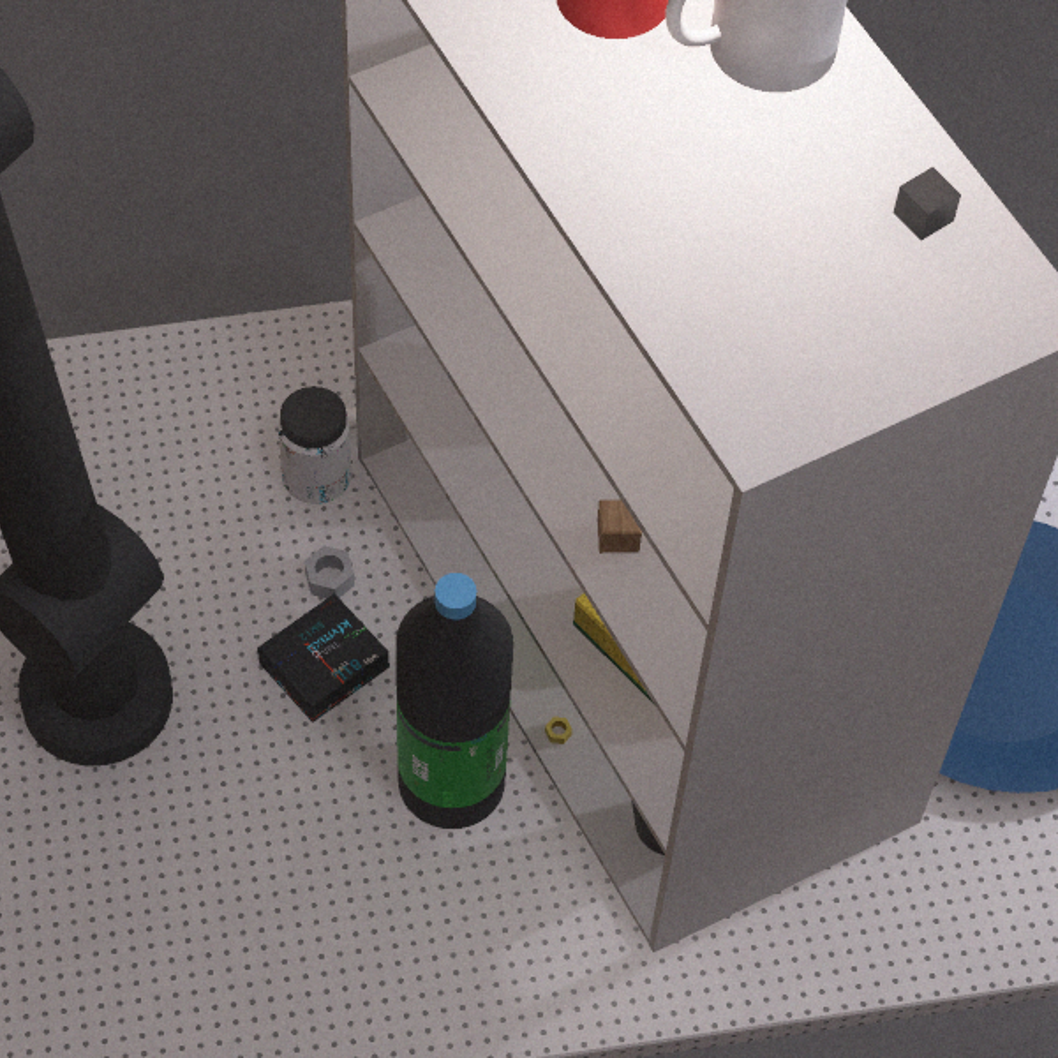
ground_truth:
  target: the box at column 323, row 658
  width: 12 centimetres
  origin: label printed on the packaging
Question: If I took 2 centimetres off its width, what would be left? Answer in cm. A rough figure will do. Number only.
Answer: 10

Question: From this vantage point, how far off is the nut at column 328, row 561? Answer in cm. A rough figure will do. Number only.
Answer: 317

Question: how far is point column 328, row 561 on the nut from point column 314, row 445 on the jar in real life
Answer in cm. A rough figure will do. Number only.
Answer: 15

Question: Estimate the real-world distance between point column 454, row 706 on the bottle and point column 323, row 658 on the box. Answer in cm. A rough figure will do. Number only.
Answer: 35

